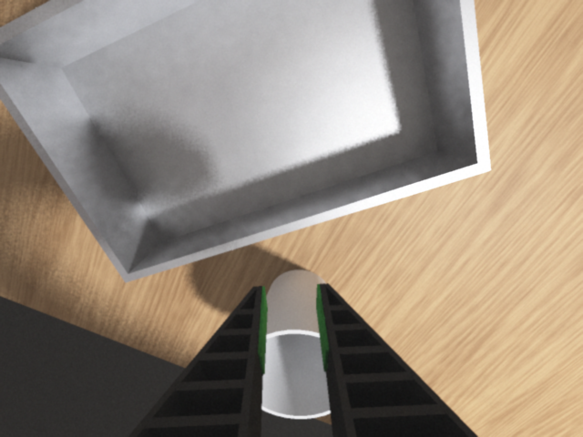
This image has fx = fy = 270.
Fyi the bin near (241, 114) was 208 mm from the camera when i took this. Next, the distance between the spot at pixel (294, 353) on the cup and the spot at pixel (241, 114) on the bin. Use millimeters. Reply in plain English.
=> Straight line: 210 mm.
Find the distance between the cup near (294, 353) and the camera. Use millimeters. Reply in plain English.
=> The camera is 246 mm from the cup near (294, 353).
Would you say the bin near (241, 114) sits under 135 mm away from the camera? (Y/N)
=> N
